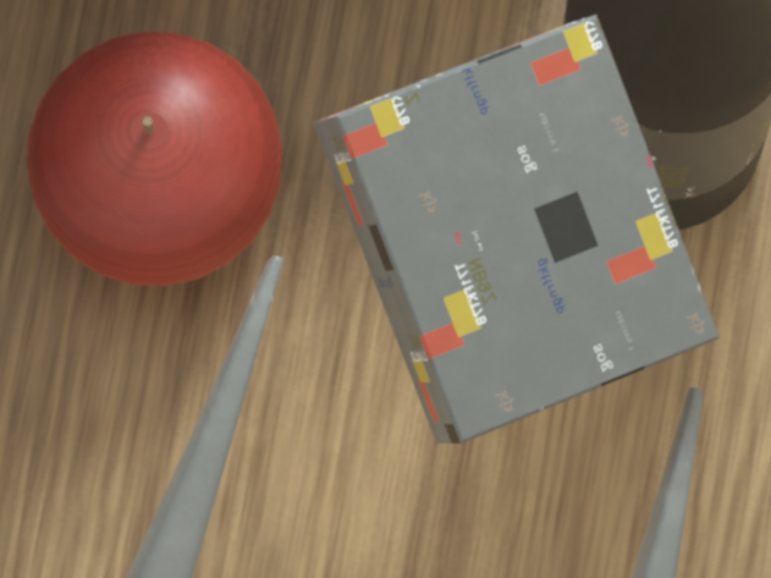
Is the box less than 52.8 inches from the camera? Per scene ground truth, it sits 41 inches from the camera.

yes

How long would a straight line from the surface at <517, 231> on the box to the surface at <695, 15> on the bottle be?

The 3D distance between the surface at <517, 231> on the box and the surface at <695, 15> on the bottle comes to 3.1 inches.

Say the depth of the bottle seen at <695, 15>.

The camera sees the bottle seen at <695, 15> at a depth of 42.9 inches.

